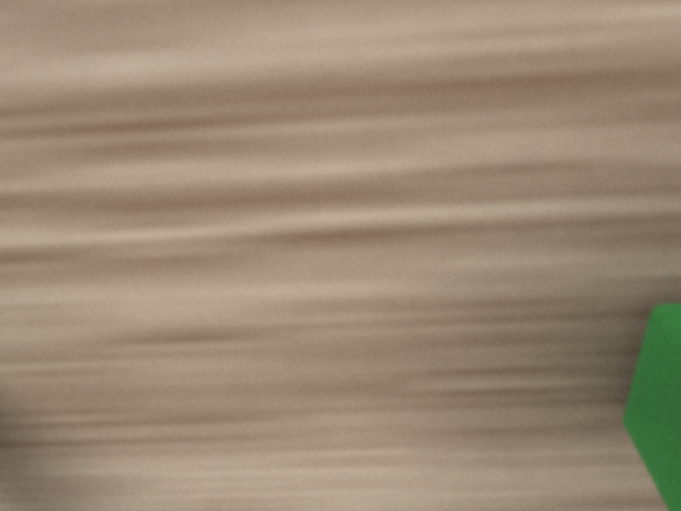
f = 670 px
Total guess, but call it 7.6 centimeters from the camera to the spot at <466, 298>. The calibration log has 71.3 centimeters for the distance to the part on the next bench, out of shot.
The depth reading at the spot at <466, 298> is 8.4 centimeters.
